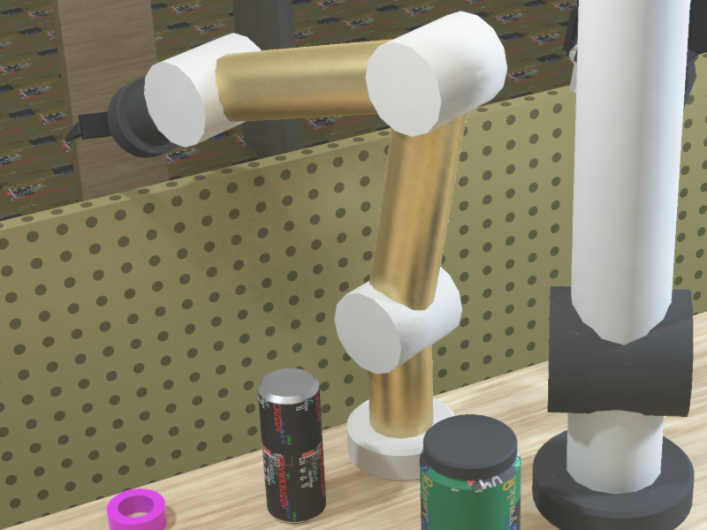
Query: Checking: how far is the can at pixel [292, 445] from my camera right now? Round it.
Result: 141cm
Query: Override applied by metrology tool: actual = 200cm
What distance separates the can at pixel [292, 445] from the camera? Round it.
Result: 200cm
